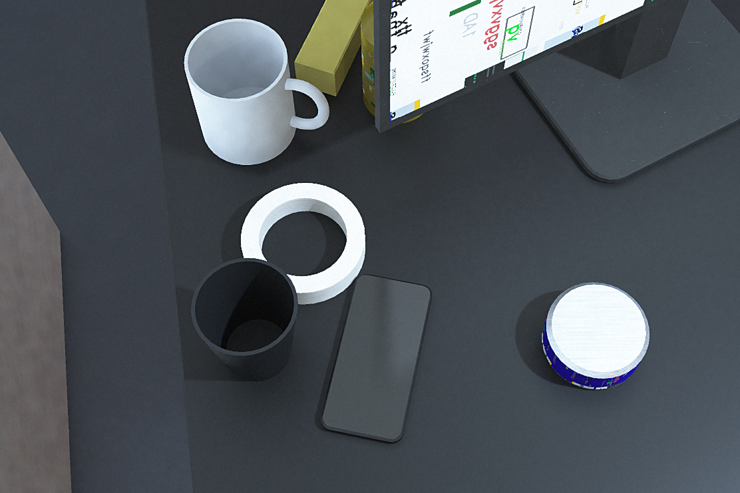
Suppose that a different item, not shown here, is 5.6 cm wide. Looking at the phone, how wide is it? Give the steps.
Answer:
Distance from the camera ≈ 86.8 cm
Edge pixels: (337, 349), (417, 366)
Apparent span = √((417 - 337)² + (366 - 349)²) = 82 px
Focal length ≈ 1050 px
True span = distance from the camera · apparent span / focal length = 86.8 · 82 / 1050 = 6.8 cm
